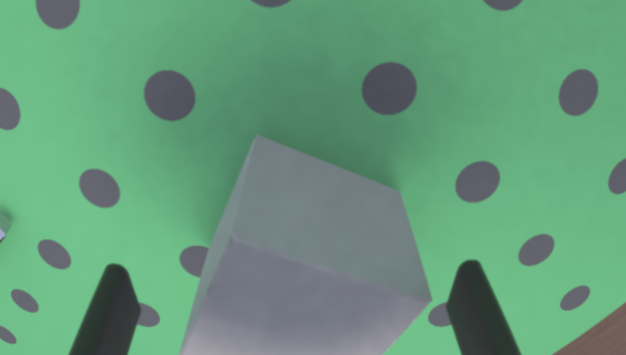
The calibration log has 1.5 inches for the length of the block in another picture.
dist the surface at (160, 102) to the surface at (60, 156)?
Around 1.8 inches
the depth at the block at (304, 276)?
Around 3.8 inches
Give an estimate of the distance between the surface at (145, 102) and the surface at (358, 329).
Around 3.6 inches
